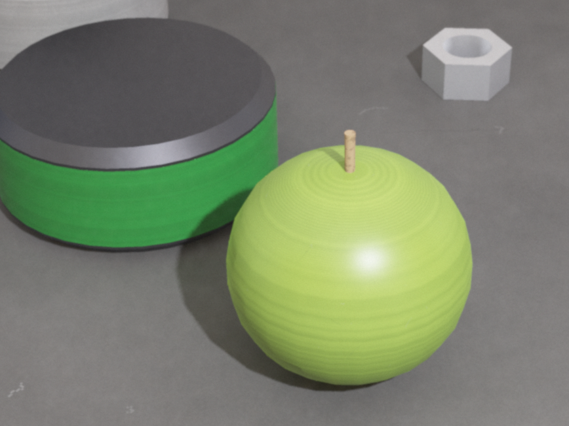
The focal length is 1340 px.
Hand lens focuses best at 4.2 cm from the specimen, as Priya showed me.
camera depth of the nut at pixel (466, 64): 43.9 cm
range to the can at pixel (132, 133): 36.7 cm
